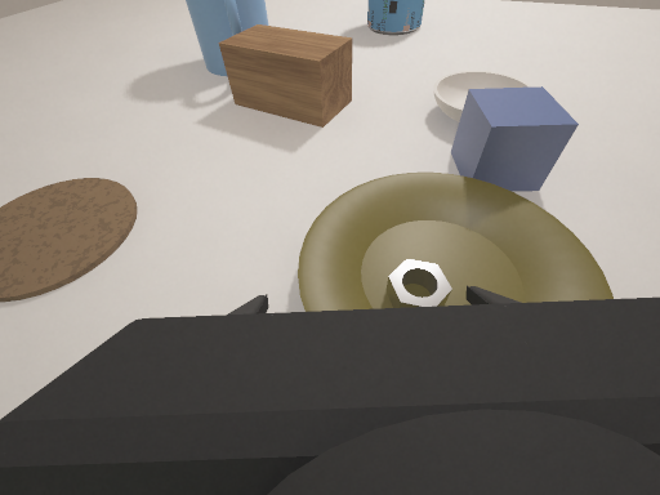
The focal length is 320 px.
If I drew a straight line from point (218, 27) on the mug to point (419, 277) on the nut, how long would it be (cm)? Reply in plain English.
Point (218, 27) on the mug and point (419, 277) on the nut are 32.7 cm apart.
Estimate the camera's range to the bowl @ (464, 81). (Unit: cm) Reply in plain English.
The bowl @ (464, 81) sits 29.4 cm from the camera.
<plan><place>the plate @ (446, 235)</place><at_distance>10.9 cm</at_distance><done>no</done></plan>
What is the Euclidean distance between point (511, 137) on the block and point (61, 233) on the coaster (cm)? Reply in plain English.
The segment joining point (511, 137) on the block and point (61, 233) on the coaster has a length of 28 cm.
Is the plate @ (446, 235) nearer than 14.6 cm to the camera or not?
No
